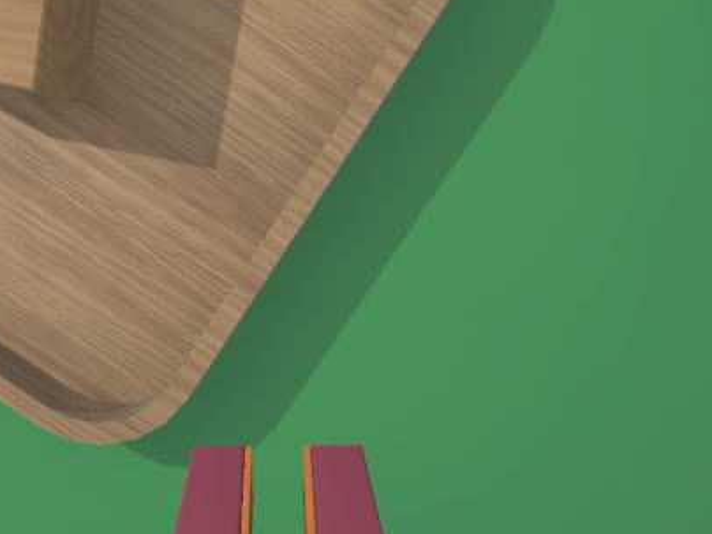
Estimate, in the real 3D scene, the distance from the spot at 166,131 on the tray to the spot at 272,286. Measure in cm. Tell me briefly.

That's roughly 7 centimetres.

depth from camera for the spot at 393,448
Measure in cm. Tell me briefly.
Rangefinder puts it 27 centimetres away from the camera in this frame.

From what you told me, 27 centimetres.

